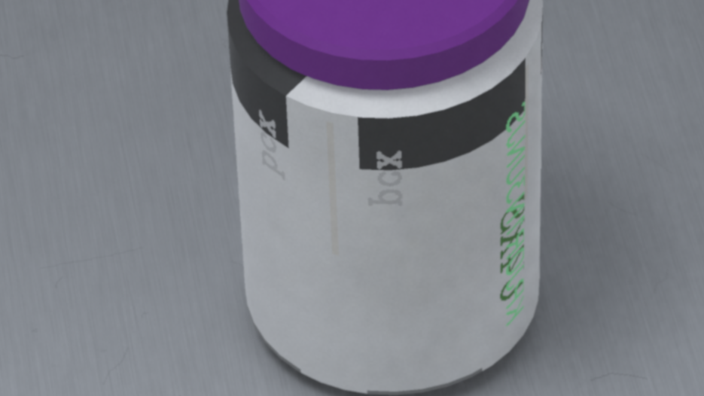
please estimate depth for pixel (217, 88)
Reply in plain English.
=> Maybe 47.5 inches.
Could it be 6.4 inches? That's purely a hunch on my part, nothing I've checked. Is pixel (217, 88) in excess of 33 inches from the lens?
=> yes
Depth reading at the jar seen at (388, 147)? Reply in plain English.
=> Somewhere near 40.8 inches.
